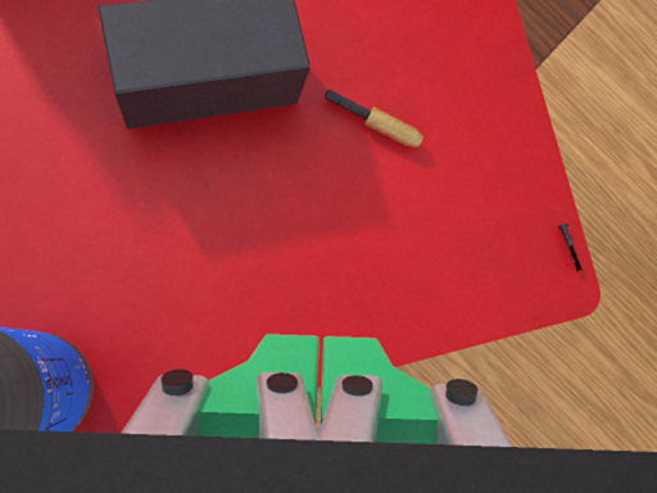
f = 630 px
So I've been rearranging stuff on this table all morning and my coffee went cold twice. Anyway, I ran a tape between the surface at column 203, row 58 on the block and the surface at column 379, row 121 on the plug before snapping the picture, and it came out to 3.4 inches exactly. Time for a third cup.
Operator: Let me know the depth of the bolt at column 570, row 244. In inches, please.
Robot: 12 inches
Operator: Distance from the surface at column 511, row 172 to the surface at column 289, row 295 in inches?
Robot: 5 inches
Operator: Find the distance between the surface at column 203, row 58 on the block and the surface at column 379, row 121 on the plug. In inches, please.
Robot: 3.4 inches
